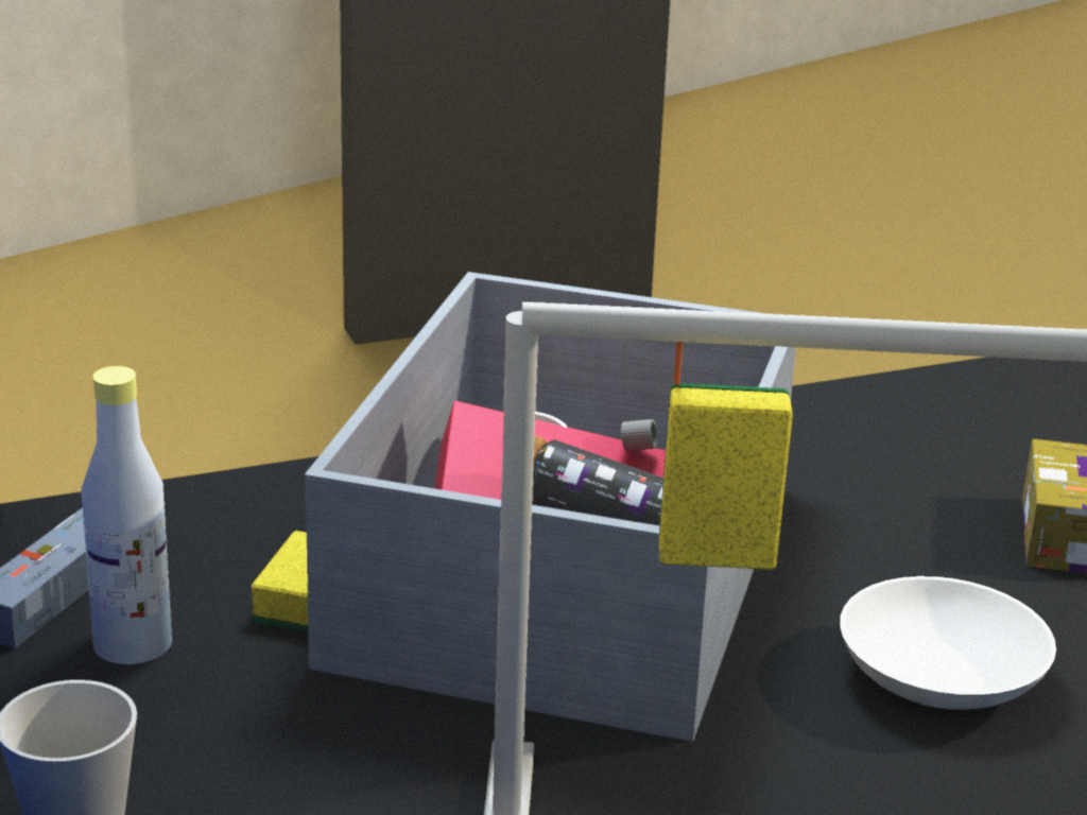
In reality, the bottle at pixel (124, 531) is 0.06 m wide.
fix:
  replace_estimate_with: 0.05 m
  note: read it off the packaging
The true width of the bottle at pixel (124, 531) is 0.05 m.
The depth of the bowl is 1.35 m.
